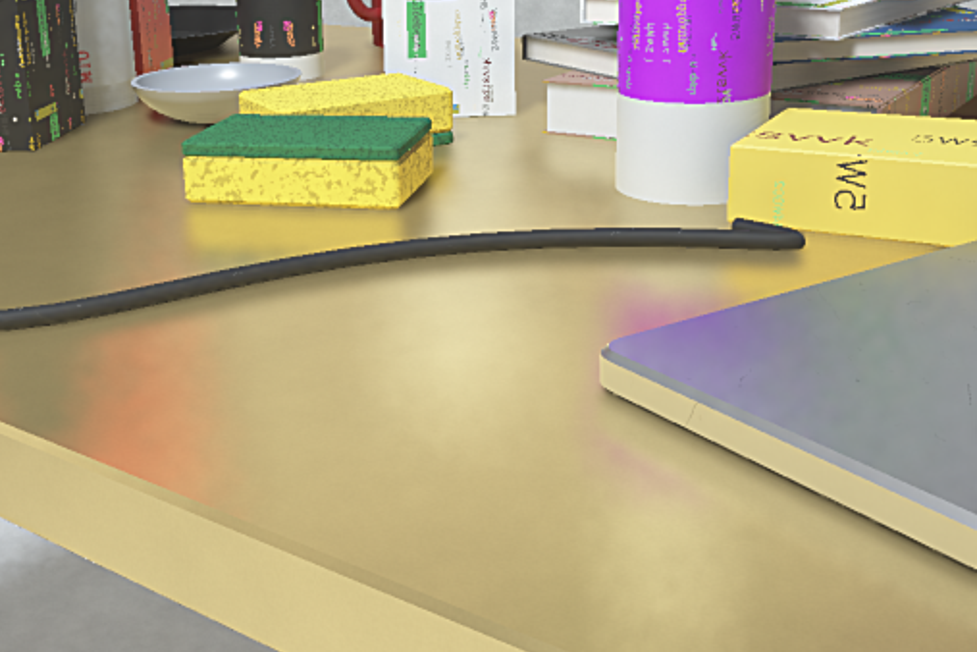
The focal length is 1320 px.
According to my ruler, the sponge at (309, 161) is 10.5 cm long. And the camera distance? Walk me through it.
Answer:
Real size: about 10.5 cm (given)
Endpoints: (183, 159), (432, 163)
Size in pixels = sqrt((432 - 183)^2 + (163 - 159)^2) = 249 px
Distance from the camera = focal length * real size / size in pixels = 1320 * 10.5 / 249 = 55.7 cm
